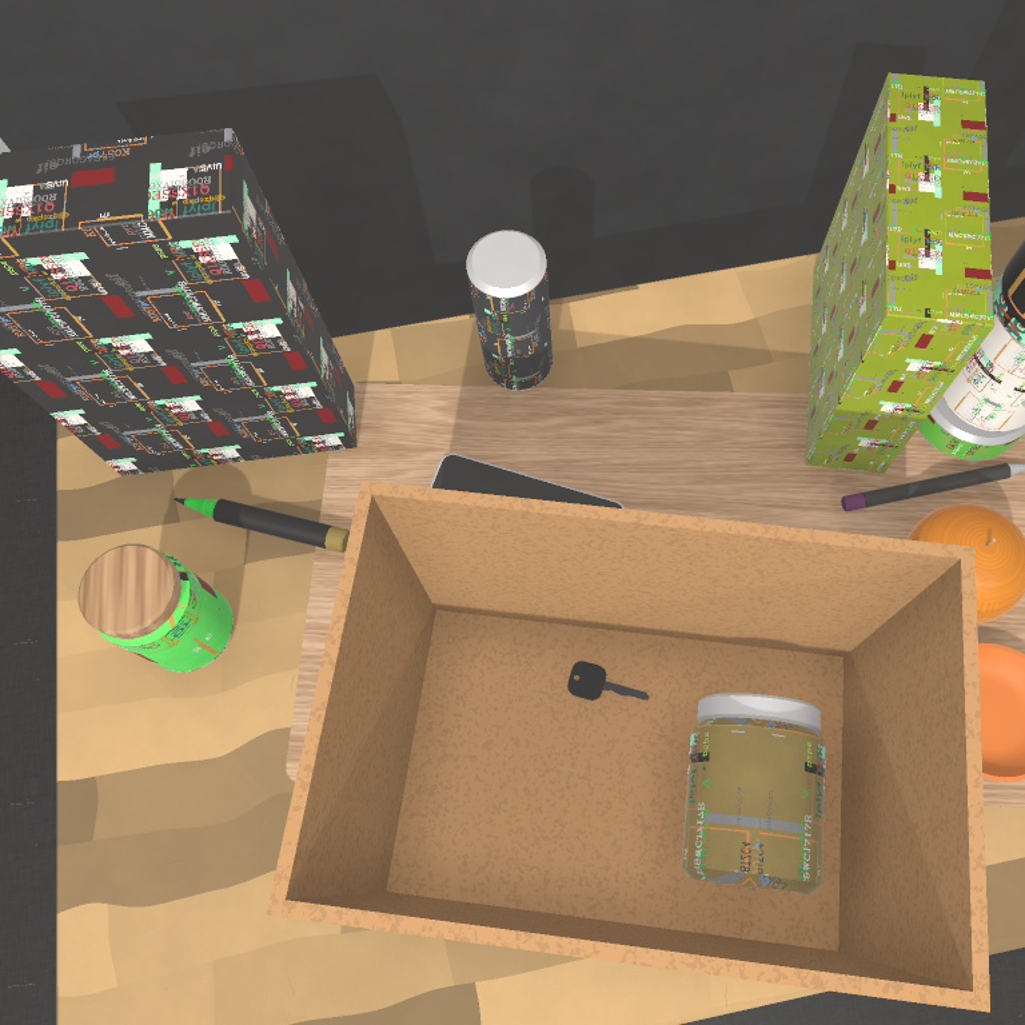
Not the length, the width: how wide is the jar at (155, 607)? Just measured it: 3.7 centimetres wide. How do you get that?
Real size = 3.7 cm (as stated)
No estimate is needed, so the answer is 3.7 cm.
